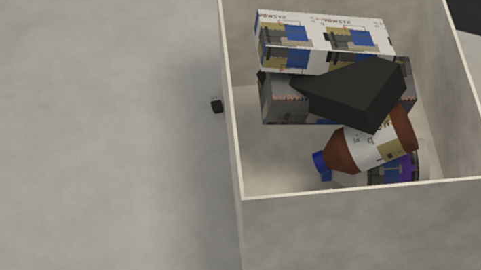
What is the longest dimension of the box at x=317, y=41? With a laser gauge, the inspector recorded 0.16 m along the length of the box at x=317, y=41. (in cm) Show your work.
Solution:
Actual size = 16.0 cm (your figure)
Answer: 16.0 cm
